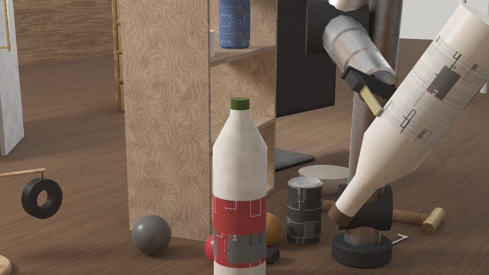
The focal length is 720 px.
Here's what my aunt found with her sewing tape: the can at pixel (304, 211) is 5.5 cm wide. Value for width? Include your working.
Physical size = 5.5 cm, as given
So the width is 5.5 cm.
